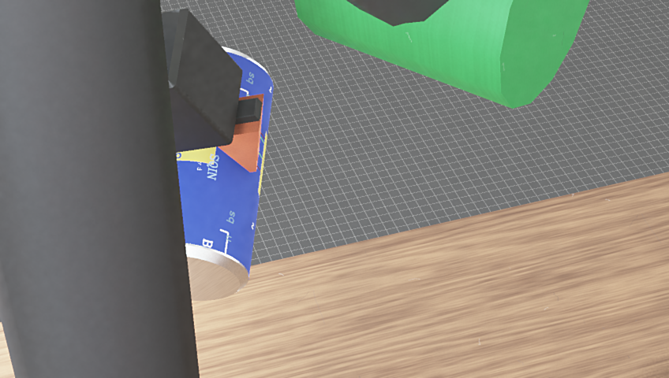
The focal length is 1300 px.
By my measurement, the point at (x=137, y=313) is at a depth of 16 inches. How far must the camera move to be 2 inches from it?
That comes to 14 inches.
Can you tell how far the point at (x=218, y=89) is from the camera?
That's 26 inches.
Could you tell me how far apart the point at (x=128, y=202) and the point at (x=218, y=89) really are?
It comes to 11 inches.
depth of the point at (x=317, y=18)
It's 20 inches away.
